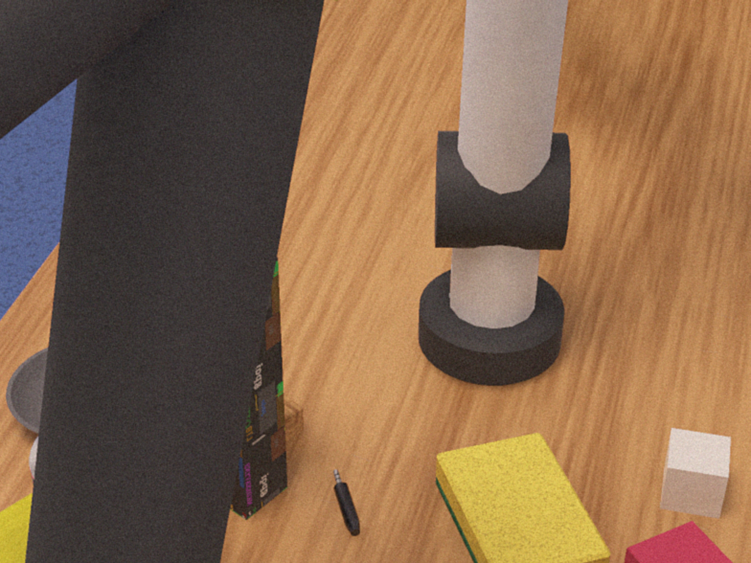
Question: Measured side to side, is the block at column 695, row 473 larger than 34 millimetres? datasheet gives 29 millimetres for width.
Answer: No

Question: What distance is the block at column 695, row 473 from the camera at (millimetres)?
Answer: 686

